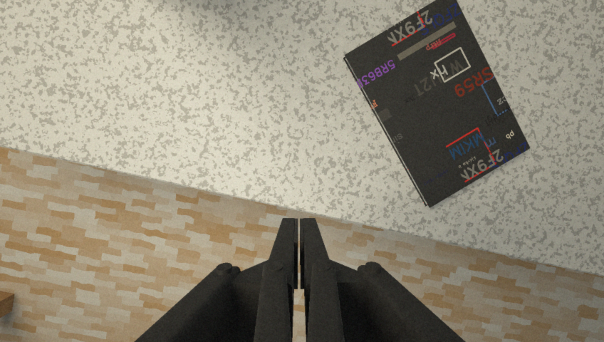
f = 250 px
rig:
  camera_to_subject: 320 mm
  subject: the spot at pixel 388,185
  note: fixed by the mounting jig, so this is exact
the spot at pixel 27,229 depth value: 1059 mm.
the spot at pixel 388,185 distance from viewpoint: 320 mm.
